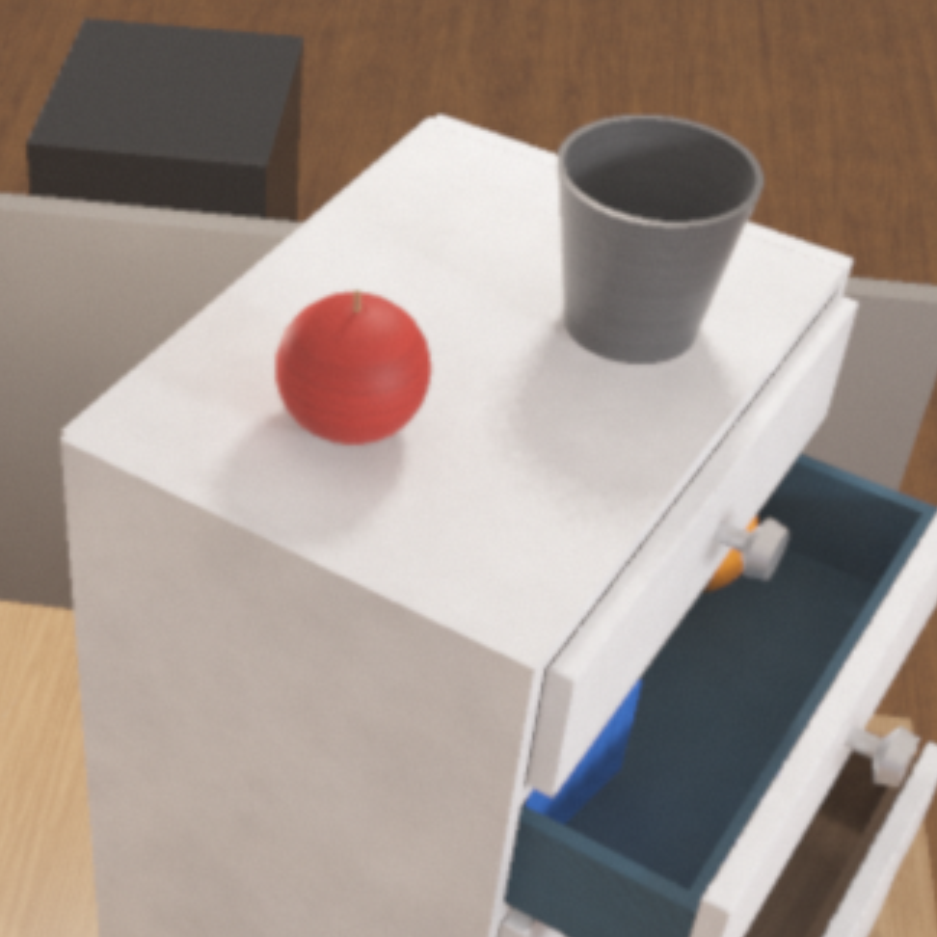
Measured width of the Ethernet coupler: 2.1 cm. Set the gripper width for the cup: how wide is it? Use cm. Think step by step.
Distance from the camera ≈ 79.8 cm
Edge pixels: (562, 240), (738, 240)
Span in pixels = 738 − 562 = 176 px
Focal length ≈ 1840 px
Physical span = distance from the camera × span in pixels / focal length = 79.8 × 176 / 1840 = 7.6 cm
